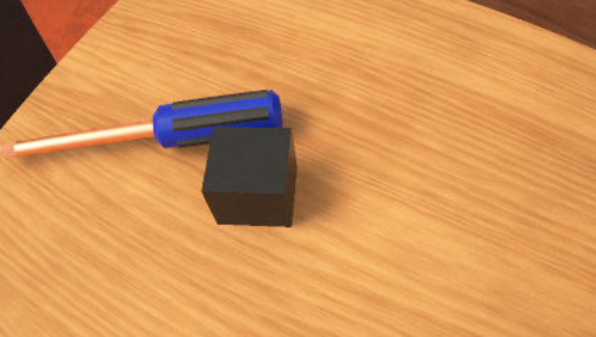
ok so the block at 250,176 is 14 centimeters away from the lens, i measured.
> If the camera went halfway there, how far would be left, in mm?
70
